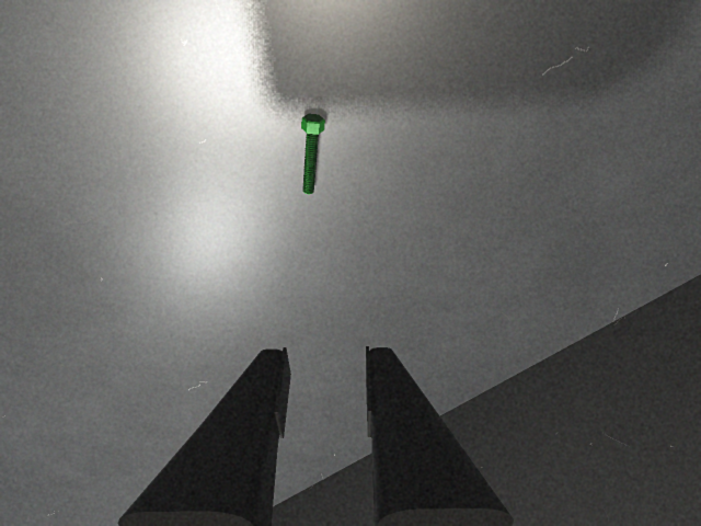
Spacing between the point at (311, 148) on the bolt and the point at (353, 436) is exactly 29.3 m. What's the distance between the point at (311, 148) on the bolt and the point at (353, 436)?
29.3 m can't be right. It looks like about 29.3 centimetres.
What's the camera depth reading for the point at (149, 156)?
Its depth is about 22.3 centimetres.
